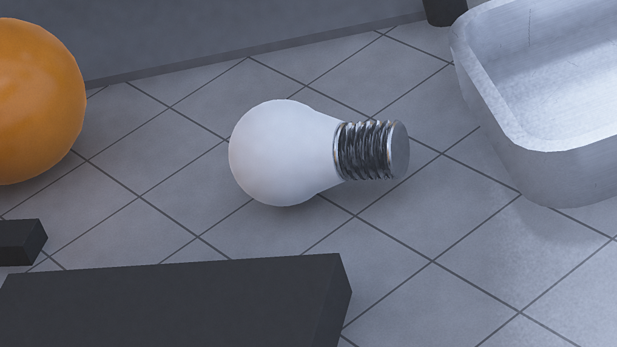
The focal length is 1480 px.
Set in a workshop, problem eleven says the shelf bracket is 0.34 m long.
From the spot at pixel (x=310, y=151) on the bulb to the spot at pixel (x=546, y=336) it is 0.14 m.
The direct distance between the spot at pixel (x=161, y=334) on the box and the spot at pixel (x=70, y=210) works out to 0.15 m.
